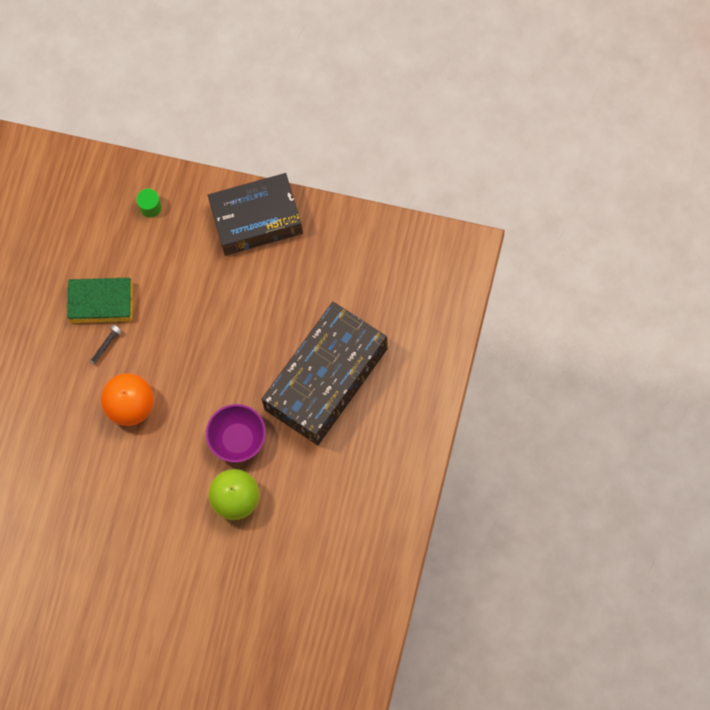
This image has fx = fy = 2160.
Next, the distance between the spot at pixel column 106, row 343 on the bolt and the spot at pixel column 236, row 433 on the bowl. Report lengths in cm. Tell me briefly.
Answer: Around 23 centimetres, point to point.
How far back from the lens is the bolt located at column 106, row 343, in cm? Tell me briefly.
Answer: Approximately 310 centimetres.
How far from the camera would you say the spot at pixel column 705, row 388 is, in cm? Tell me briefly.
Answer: Depth: 399 centimetres.
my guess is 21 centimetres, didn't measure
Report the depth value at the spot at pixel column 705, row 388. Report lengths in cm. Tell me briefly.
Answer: It's about 399 centimetres away.
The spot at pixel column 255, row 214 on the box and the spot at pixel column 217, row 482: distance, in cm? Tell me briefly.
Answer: It comes to 40 centimetres.
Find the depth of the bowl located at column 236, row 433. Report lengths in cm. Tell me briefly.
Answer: Approximately 306 centimetres.
